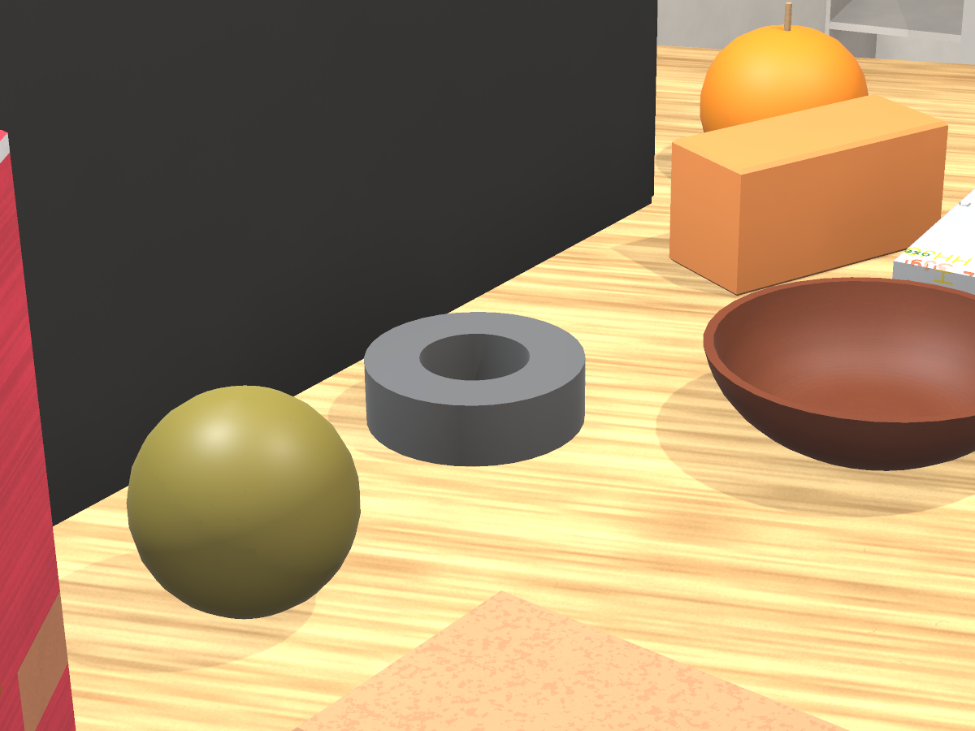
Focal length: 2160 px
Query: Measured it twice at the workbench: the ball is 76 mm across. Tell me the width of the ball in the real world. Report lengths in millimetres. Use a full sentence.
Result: Measured across, the ball comes to 76 mm.
